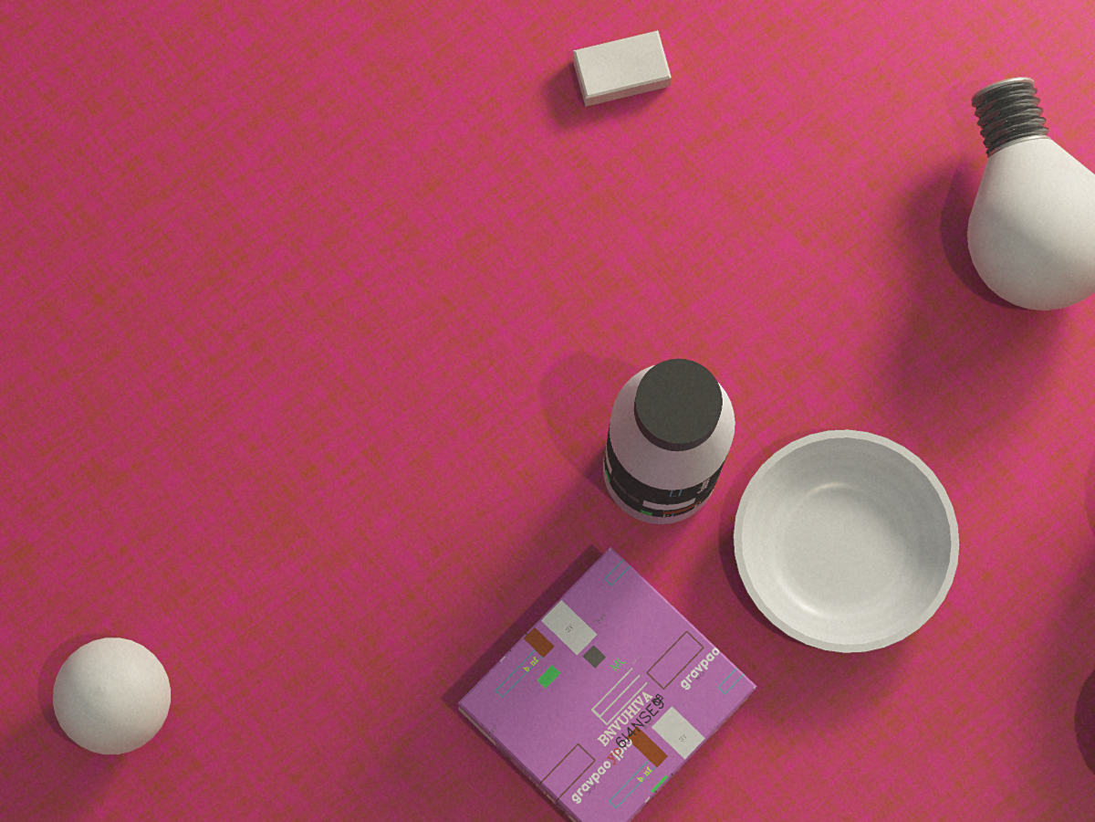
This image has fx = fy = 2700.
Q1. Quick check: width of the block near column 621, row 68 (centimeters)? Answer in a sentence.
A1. Width-wise, the block near column 621, row 68 comes in at 2 cm.

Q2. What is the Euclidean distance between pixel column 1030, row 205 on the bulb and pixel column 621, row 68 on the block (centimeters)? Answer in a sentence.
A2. Pixel column 1030, row 205 on the bulb and pixel column 621, row 68 on the block are 17 cm apart.

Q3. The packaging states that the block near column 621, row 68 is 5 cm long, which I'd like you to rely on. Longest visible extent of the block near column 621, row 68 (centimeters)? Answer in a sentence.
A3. Along its longest axis, the block near column 621, row 68 measures 5 cm.

